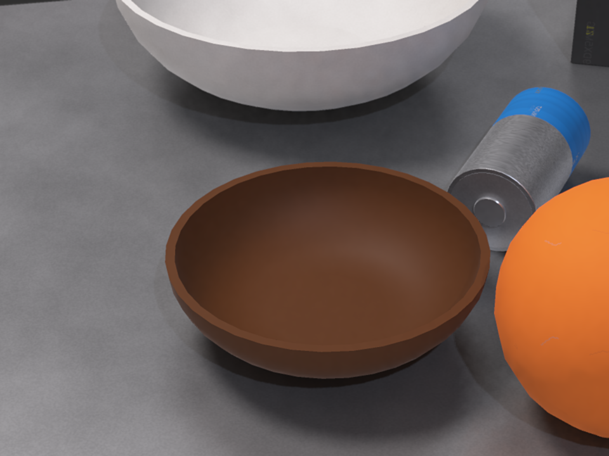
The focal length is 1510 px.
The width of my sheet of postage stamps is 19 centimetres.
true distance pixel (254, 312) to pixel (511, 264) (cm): 10
